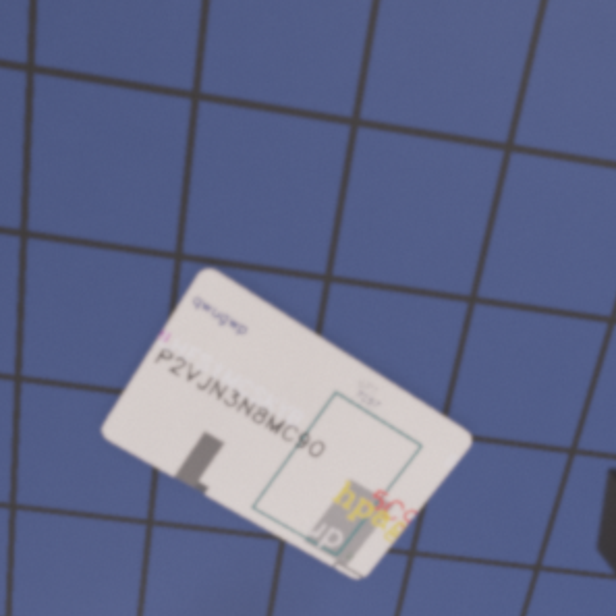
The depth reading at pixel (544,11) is 0.147 meters.
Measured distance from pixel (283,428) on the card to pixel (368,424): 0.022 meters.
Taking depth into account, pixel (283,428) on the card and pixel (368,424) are 0.022 meters apart.
